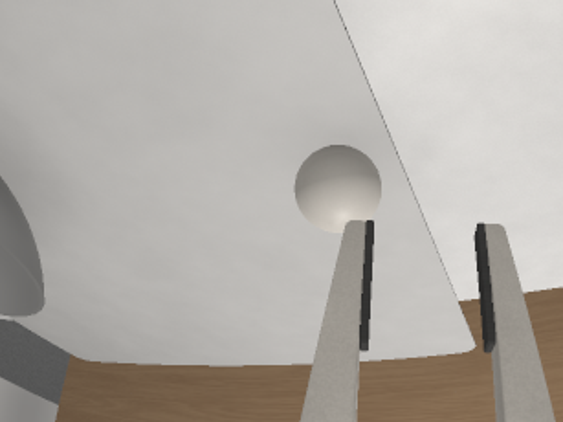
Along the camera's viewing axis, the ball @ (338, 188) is 20.1 cm out.
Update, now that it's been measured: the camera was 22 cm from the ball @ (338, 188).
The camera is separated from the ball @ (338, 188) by 22 cm.
